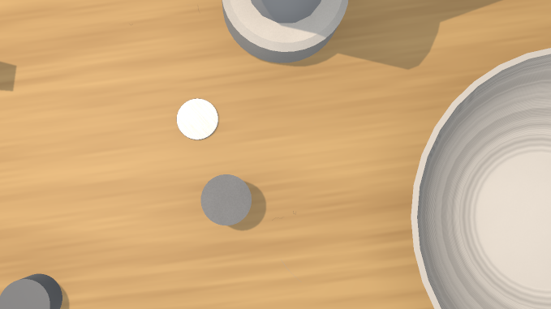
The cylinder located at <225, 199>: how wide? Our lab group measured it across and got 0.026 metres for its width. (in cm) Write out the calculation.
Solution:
Real size = 2.6 cm (given)
Answer: 2.6 cm
